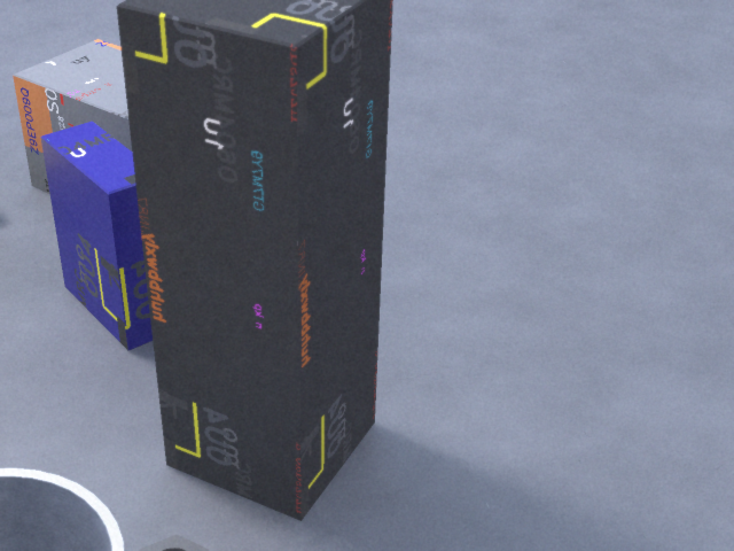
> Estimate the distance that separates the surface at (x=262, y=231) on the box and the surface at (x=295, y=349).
Approximately 4.7 centimetres.
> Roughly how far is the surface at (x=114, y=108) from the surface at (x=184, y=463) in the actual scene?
Approximately 21.1 centimetres.
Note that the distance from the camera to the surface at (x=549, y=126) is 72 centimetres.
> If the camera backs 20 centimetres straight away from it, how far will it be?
92 centimetres.
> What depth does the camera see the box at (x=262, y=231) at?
Approximately 35.8 centimetres.
